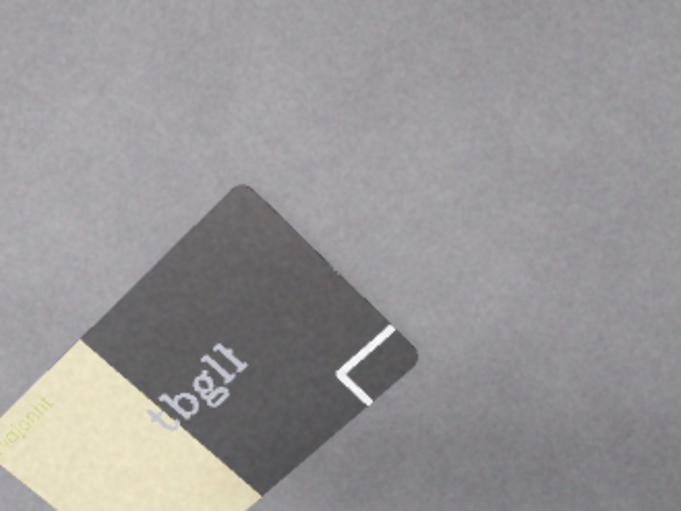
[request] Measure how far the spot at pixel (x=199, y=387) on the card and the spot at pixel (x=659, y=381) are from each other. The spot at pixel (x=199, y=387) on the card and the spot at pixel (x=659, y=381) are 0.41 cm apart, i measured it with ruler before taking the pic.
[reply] It looks closer to 9.9 cm, so I'd double-check that 0.41 cm.
